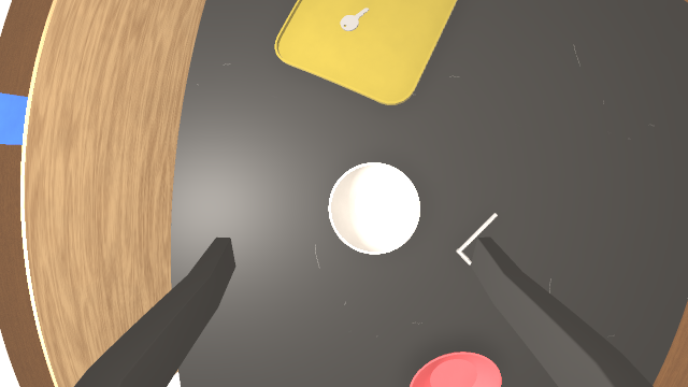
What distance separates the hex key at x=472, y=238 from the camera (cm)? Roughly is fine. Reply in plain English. Estimated at 38 cm.
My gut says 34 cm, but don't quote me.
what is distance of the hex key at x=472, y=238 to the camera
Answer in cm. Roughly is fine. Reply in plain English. Roughly 38 cm from the viewpoint.
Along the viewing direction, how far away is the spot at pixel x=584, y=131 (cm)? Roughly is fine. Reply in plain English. 35 cm.
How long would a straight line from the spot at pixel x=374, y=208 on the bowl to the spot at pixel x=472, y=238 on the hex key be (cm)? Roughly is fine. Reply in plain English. That's roughly 13 cm.
